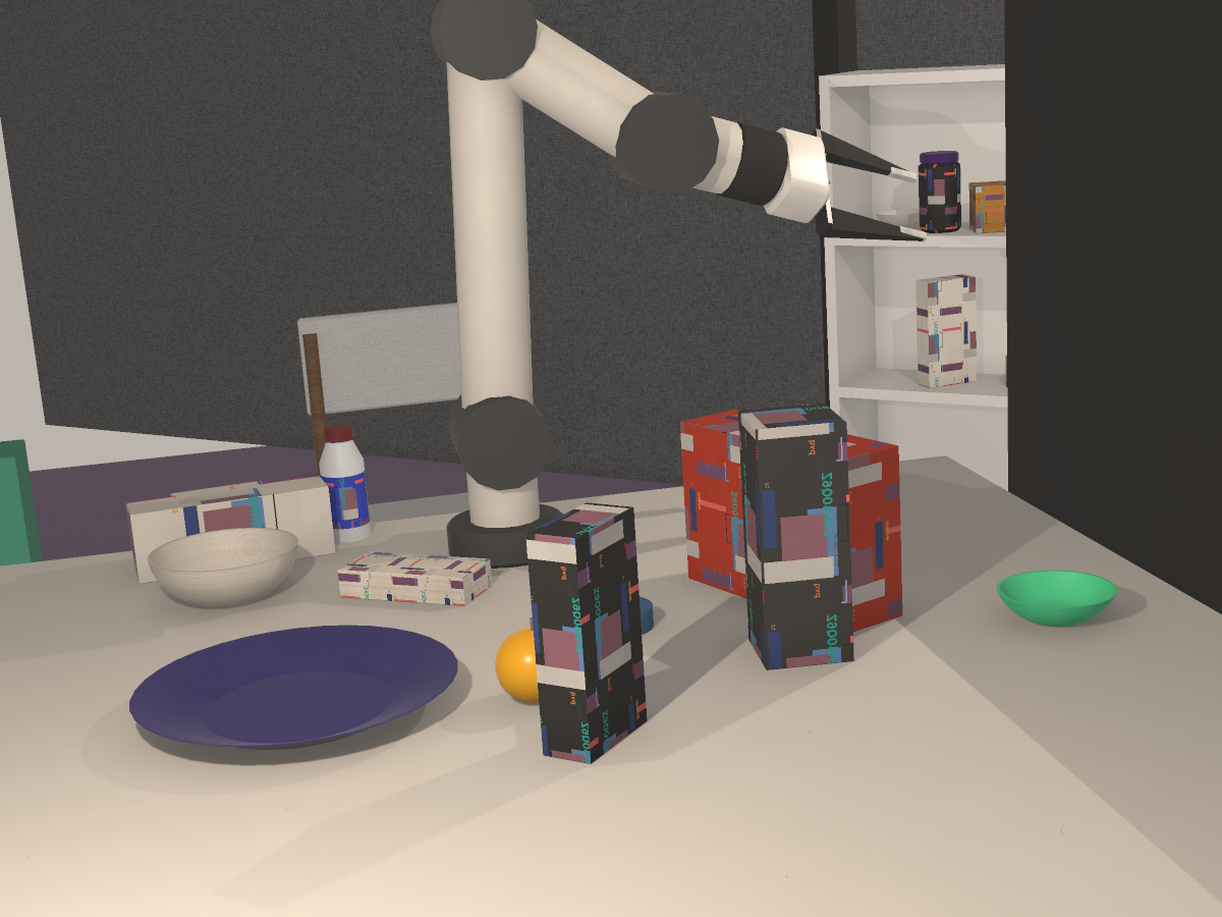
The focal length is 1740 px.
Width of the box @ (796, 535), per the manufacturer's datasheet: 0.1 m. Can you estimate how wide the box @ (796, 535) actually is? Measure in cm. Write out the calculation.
True size = 10.0 cm, as given
No estimate is needed, so the answer is 10.0 cm.
